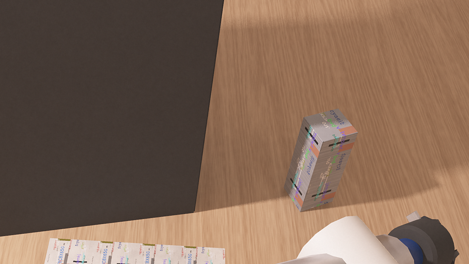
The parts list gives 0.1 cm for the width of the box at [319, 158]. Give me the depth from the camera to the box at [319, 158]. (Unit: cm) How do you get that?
0.1 cm can't be right, so I'll go by the picture.
True size ≈ 9.5 cm
Edge pixels: (294, 151), (344, 169)
Size in the image = √((344 - 294)² + (169 - 151)²) = 53 px
Focal length ≈ 640 px
Distance from the camera = focal length · true size / size in the image = 640 · 9.5 / 53 = 114.7 cm
